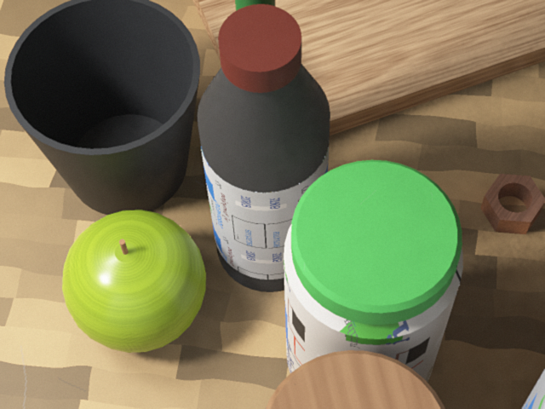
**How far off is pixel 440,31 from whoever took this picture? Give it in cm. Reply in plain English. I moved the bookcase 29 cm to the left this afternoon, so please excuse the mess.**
Pixel 440,31 has a depth from the camera of 57.6 cm.

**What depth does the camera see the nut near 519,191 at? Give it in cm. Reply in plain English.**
In camera coordinates, the nut near 519,191 has a depth of 53.8 cm.

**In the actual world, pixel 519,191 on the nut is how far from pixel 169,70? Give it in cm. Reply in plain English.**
From pixel 519,191 on the nut to pixel 169,70 it is 18.2 cm.

